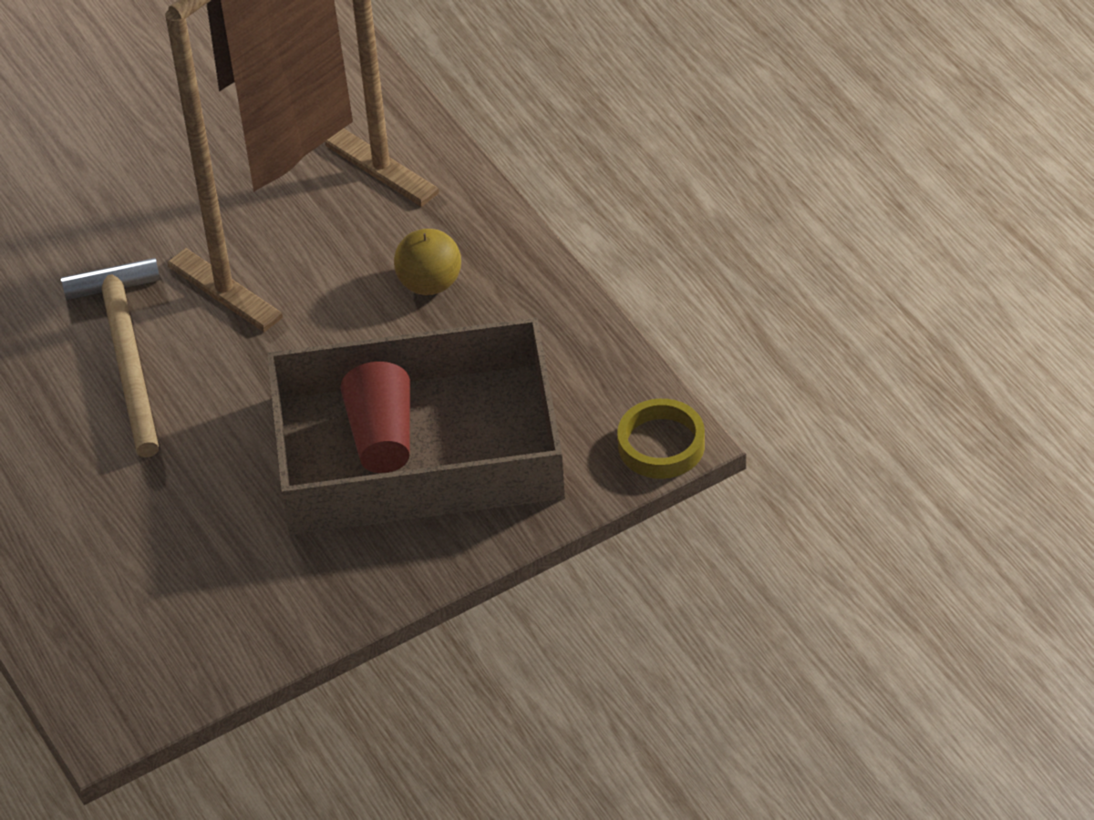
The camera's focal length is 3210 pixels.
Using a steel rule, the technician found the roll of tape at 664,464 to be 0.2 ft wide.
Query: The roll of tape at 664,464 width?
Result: 0.2 ft
